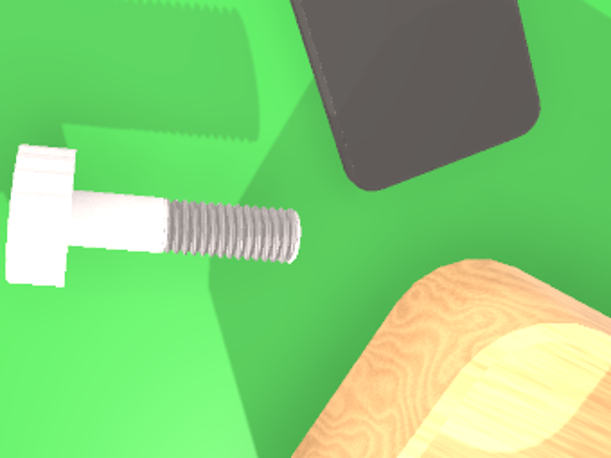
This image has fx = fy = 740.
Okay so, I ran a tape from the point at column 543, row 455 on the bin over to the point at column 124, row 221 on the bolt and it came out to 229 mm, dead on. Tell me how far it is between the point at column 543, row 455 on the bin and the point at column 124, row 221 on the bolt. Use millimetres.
229 mm

